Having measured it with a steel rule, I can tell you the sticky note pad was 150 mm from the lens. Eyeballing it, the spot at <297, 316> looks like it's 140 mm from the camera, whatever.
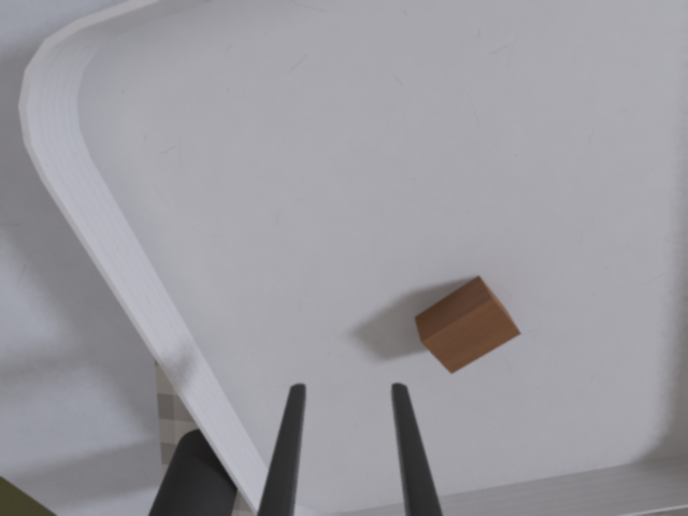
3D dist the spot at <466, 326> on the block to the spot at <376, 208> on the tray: 56 mm.
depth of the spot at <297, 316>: 175 mm.
